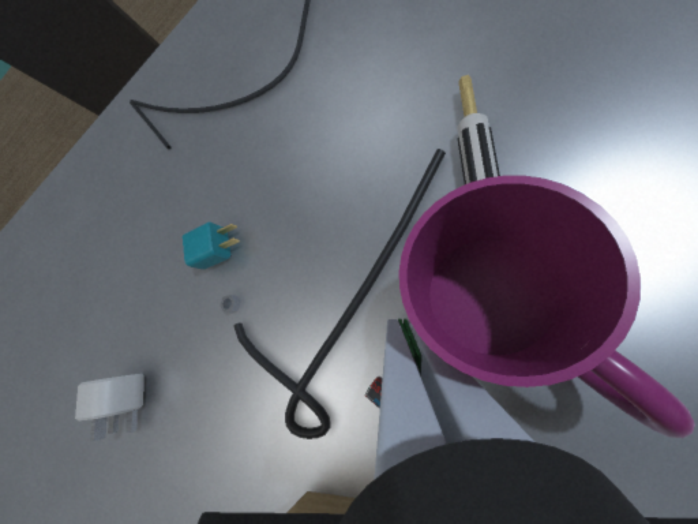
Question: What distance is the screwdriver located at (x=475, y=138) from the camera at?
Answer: 17 cm

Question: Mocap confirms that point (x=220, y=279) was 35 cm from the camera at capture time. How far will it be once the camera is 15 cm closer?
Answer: 20 cm

